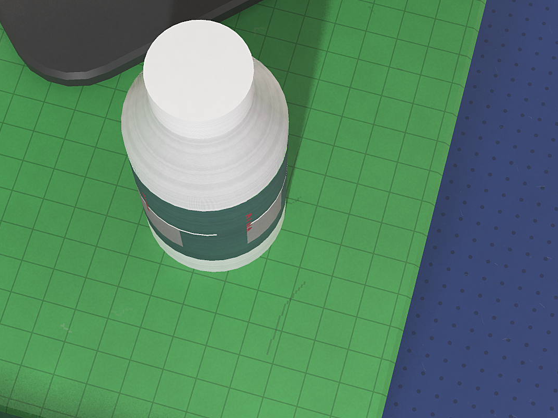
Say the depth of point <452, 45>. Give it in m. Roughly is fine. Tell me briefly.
Along the camera's viewing axis, point <452, 45> is 0.47 m out.
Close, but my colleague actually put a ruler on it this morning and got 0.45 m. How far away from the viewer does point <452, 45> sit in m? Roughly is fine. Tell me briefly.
Along the camera's viewing axis, point <452, 45> is 0.45 m out.
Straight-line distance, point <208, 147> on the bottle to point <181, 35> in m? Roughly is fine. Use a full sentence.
The segment joining point <208, 147> on the bottle and point <181, 35> has a length of 0.03 m.
